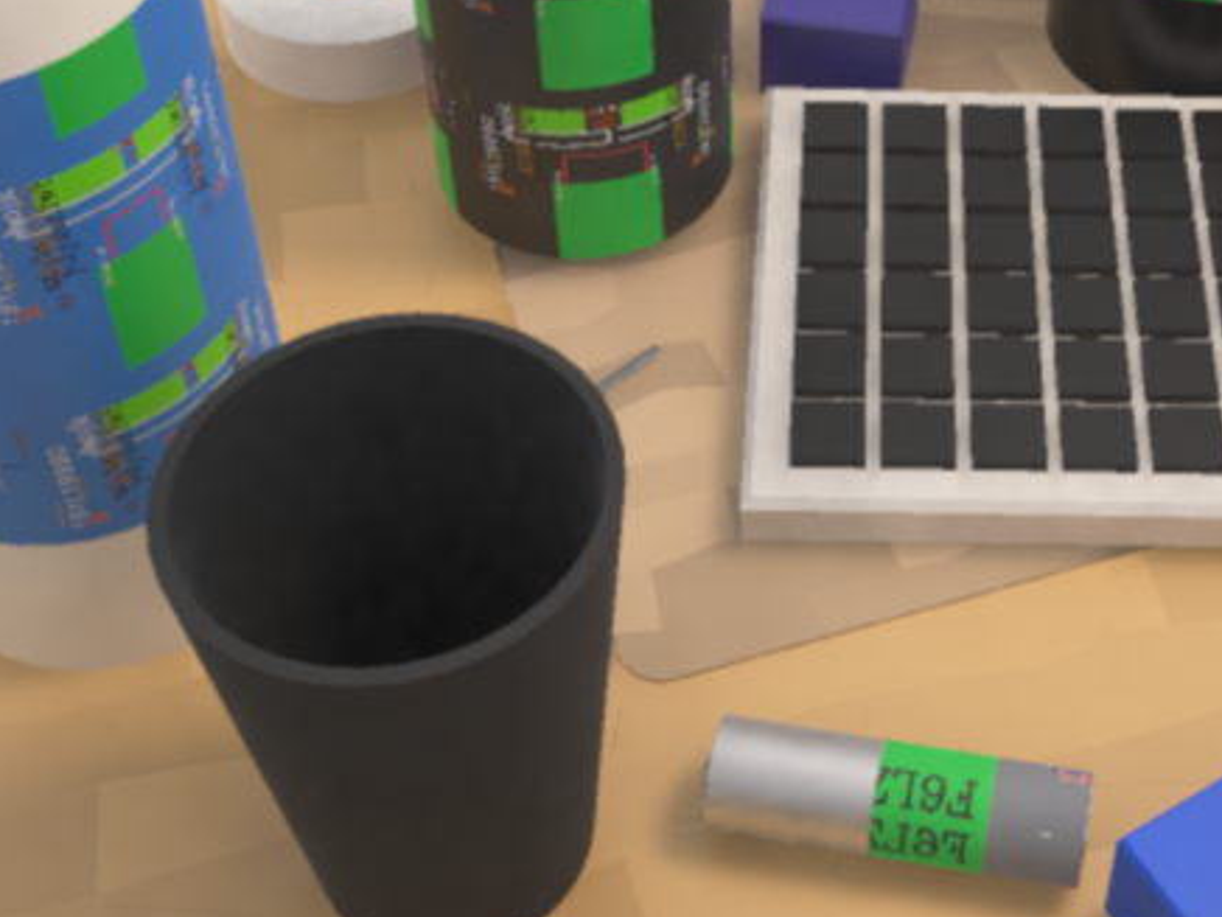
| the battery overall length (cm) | 7 |
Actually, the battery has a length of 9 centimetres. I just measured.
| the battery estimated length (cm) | 9 |
